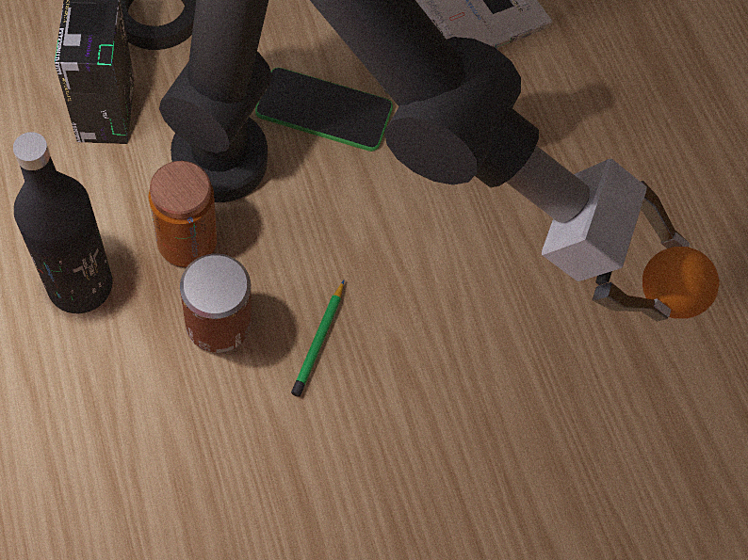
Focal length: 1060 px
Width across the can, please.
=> 7 cm.
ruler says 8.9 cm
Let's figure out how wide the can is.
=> 8.9 cm.
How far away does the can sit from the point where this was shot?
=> 139.2 cm.
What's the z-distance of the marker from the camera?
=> 150.3 cm.
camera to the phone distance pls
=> 167.3 cm.
